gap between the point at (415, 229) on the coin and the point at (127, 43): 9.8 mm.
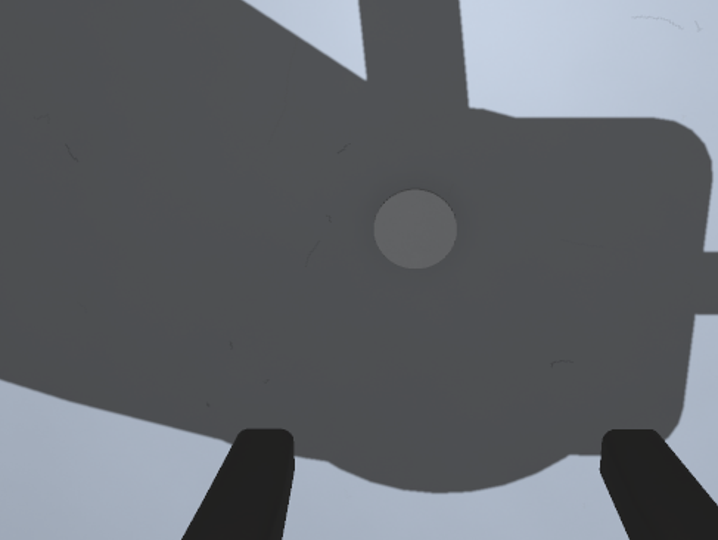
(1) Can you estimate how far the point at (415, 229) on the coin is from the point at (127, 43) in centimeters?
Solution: About 9.8cm, going by the photo. Is 9.8 mm a typo?
